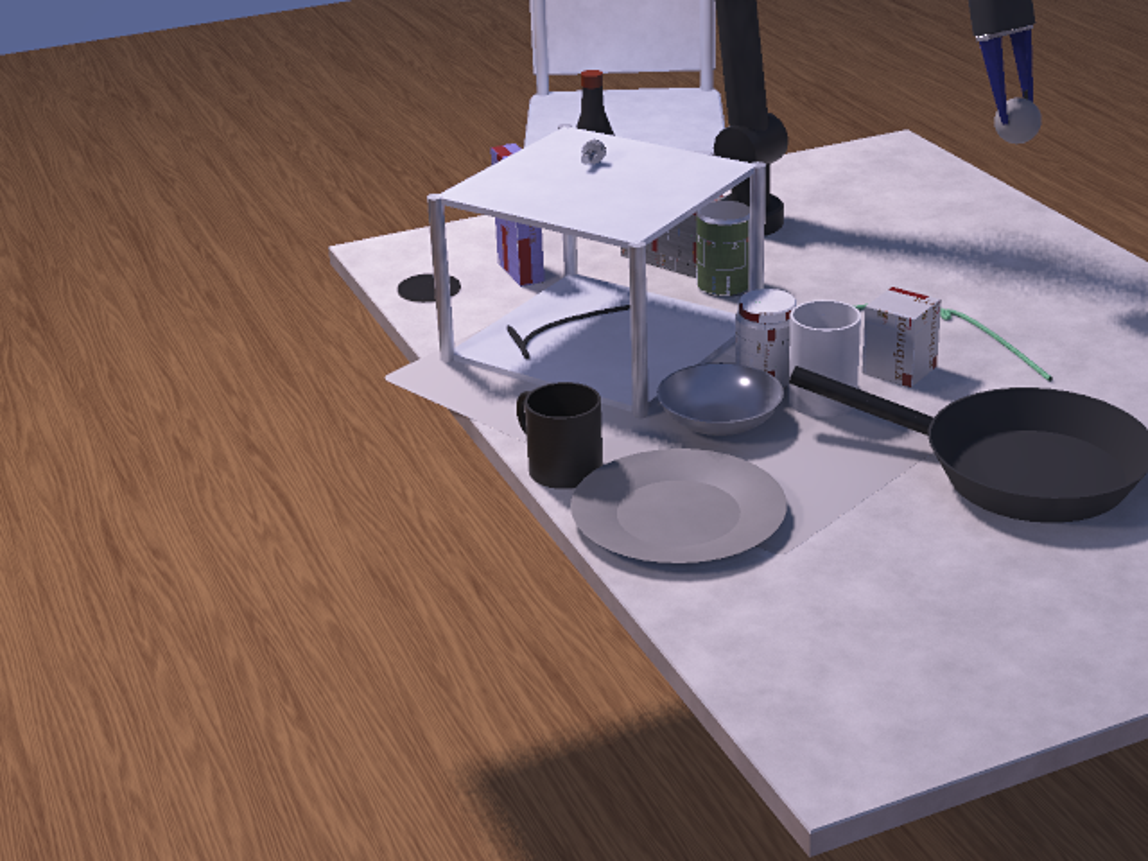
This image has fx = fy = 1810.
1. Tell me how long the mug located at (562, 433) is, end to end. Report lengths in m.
It measures roughly 0.12 metres.
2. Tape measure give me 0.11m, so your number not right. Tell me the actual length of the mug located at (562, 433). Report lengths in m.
According to the information above, 0.11 metres.
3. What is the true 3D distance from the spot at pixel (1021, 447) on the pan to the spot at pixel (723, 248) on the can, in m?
It comes to 0.47 metres.
